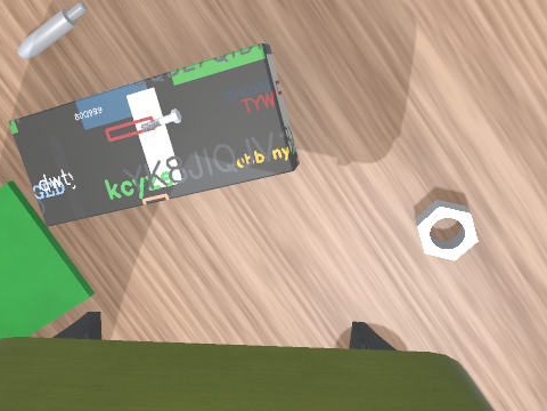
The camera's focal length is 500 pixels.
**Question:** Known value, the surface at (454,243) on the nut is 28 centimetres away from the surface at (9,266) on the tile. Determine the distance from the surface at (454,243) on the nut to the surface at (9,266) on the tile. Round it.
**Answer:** 28 centimetres

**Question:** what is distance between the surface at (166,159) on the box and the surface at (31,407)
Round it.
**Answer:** 18 centimetres

